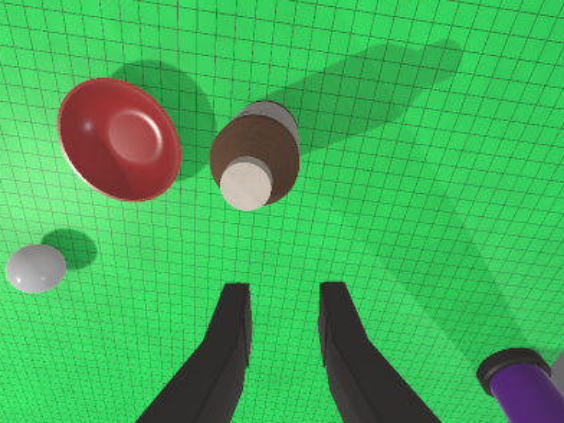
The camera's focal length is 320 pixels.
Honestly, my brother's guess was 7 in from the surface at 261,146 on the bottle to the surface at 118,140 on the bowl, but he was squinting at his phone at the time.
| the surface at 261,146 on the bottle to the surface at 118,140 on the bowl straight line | 7.9 in |
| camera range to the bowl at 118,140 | 13 in |
